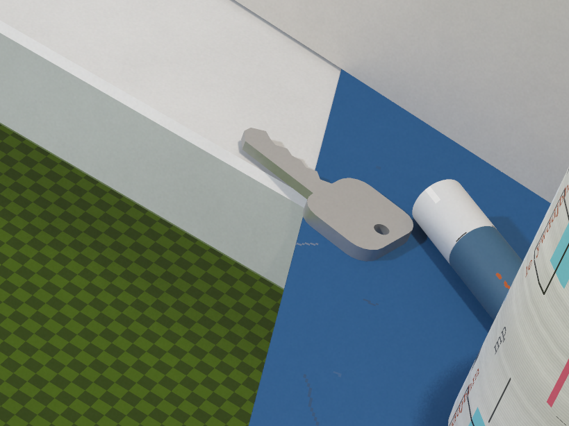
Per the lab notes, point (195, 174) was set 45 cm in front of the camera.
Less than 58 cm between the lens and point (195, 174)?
Yes
